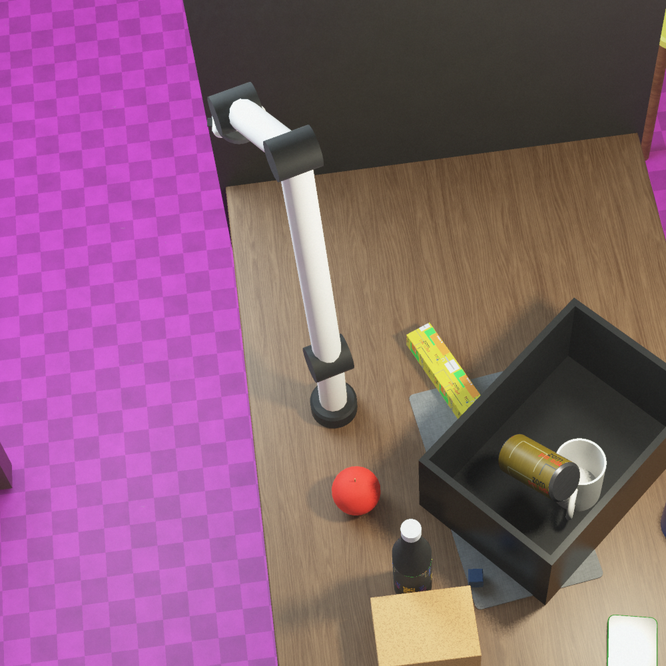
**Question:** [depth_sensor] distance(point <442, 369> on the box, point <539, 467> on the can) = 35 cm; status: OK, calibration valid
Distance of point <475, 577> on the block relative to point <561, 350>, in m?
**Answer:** 0.48 m

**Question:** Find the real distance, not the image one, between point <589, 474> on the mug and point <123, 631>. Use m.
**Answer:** 1.44 m

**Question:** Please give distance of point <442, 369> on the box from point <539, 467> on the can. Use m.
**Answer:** 0.35 m

